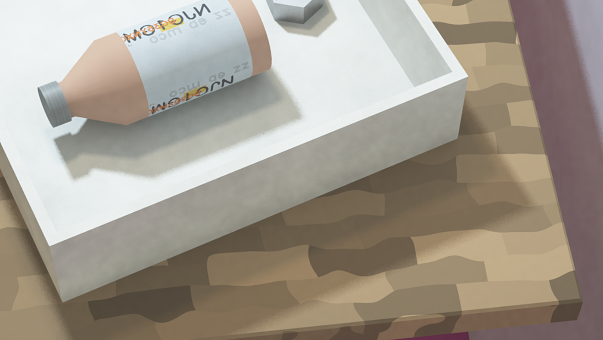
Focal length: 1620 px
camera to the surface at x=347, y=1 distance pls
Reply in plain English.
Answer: 47.5 in or so.
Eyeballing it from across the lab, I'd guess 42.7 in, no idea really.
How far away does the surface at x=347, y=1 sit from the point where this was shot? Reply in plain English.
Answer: Its depth is about 47.5 in.
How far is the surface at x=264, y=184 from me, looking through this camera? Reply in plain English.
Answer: Around 42.2 in.
